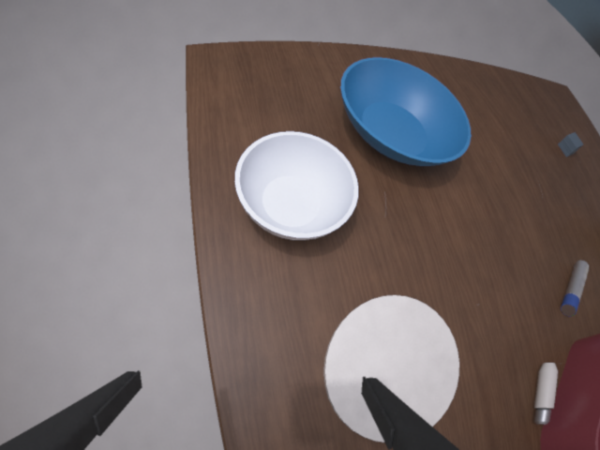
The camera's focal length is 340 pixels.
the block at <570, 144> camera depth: 362 millimetres
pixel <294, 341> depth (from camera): 213 millimetres
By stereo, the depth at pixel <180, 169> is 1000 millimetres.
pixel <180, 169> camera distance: 1000 millimetres
